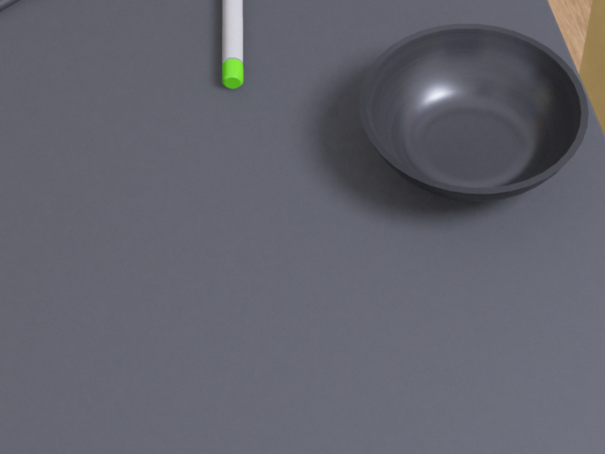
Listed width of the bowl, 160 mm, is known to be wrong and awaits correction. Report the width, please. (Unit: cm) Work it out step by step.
Depth ≈ 62.9 cm
Edge pixels: (359, 113), (588, 113)
Size in pixels = 588 - 359 = 229 px
Focal length ≈ 1560 px
True size = depth × size in pixels / focal length = 62.9 × 229 / 1560 = 9.2 cm
